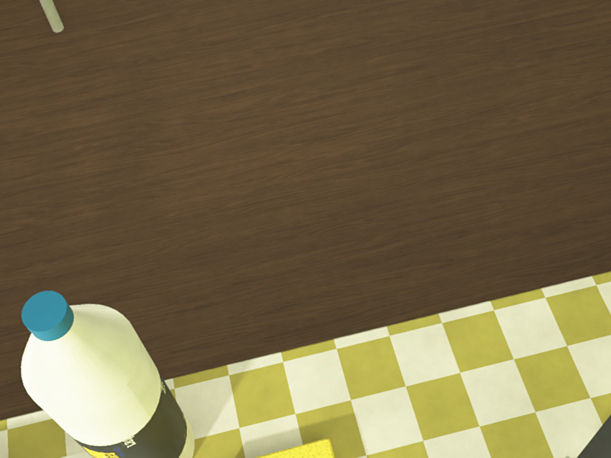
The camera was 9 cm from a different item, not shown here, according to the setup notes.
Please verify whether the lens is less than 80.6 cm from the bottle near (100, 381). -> Yes
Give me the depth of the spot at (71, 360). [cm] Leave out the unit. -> 54.4
